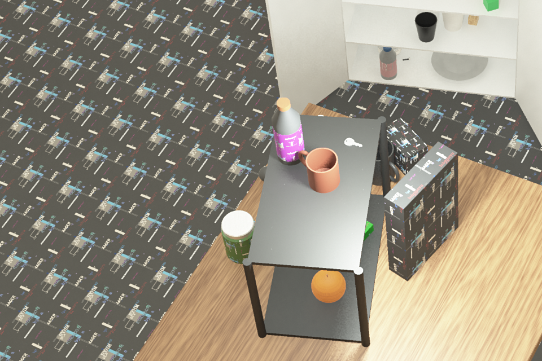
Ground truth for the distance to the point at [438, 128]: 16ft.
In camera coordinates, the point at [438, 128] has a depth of 16ft.
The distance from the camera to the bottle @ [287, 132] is 11ft.
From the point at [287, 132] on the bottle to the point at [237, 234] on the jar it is 1ft.
